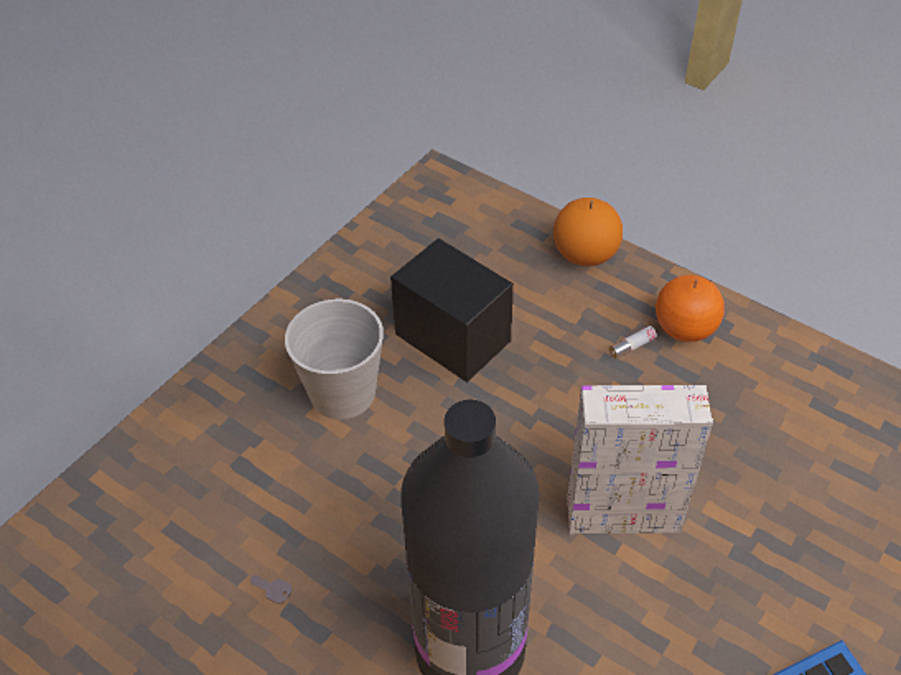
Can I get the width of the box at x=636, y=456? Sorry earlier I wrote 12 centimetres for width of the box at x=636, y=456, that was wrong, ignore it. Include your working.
Depth ≈ 81.9 cm
Edges: (572, 459), (702, 459)
Apparent size = 702 - 572 = 130 px
Focal length ≈ 1040 px
Physical size = depth × apparent size / focal length = 81.9 × 130 / 1040 = 10.2 cm
